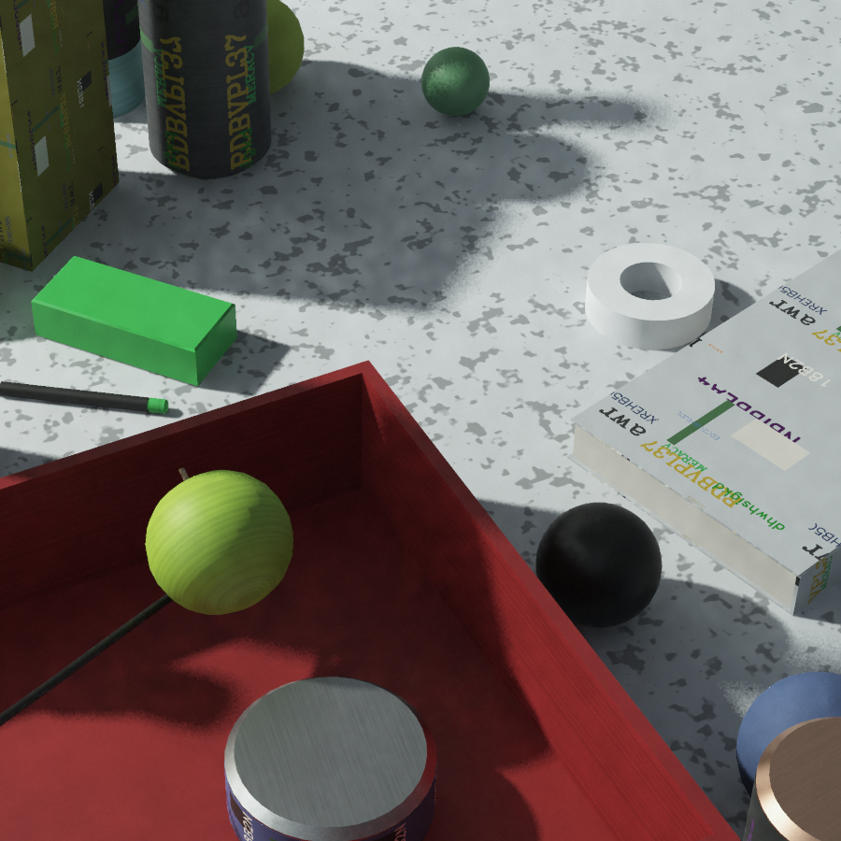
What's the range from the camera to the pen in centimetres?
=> 106.9 centimeters
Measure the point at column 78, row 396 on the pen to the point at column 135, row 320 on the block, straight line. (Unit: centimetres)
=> 5 centimeters
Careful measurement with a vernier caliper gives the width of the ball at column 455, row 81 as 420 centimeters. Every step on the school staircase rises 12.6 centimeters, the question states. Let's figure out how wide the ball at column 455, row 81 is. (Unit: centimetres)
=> I think there's been a mix-up: it looks like 3.9 centimeters, not 420 centimeters.
